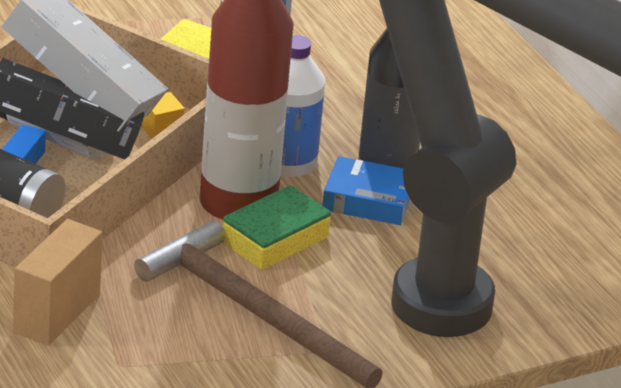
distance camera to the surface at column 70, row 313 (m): 2.91
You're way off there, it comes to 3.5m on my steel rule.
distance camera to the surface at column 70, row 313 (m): 3.5
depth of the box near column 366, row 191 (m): 3.75
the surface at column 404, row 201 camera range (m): 3.74
